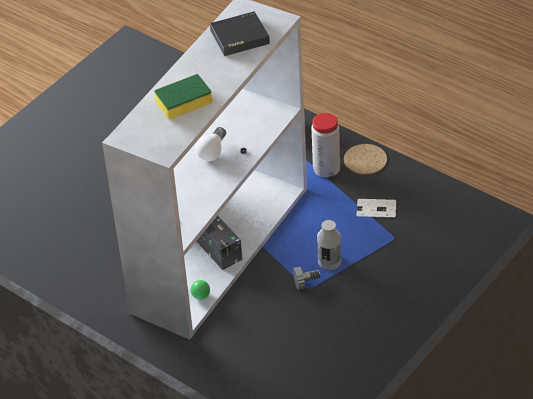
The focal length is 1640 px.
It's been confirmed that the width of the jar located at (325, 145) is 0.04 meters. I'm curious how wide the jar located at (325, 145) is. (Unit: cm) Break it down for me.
True size = 4.0 cm, as given
There's nothing to calculate: the width is 4.0 cm.
